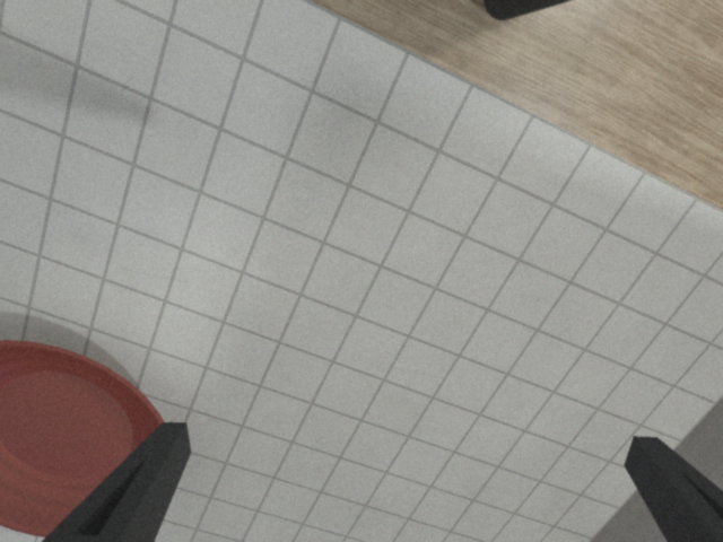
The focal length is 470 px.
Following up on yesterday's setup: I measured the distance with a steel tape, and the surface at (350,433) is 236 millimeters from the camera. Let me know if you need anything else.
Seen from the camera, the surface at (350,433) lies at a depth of 236 millimeters.
